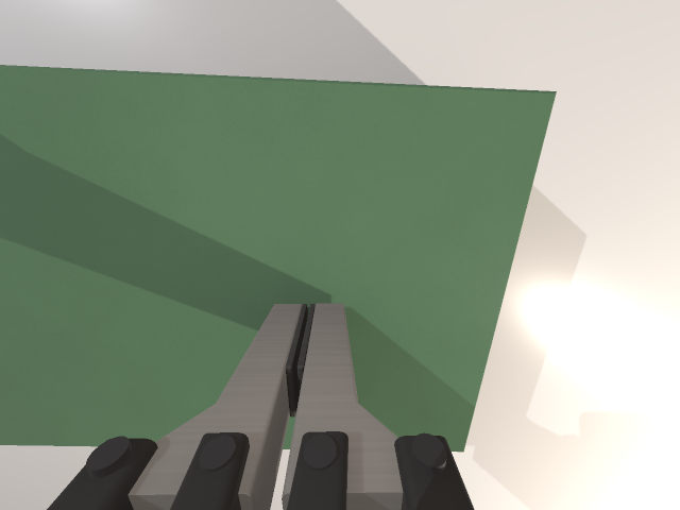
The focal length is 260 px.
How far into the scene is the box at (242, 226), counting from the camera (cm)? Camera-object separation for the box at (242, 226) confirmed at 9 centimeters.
9
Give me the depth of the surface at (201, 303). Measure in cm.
9.9
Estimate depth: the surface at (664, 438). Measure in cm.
20.3
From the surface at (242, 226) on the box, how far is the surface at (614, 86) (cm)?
19.1
